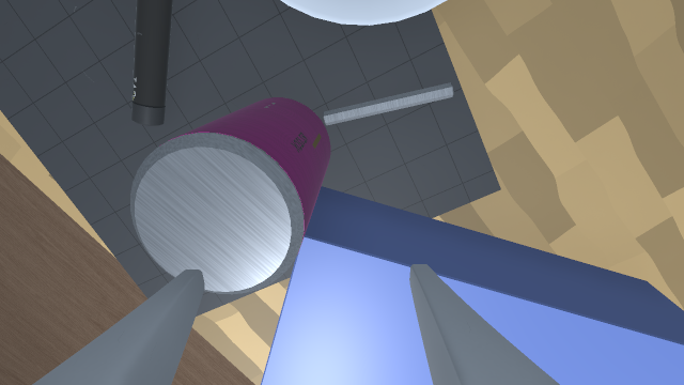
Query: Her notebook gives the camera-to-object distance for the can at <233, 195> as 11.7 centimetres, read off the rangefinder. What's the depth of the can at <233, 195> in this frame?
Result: It's 11.7 centimetres.
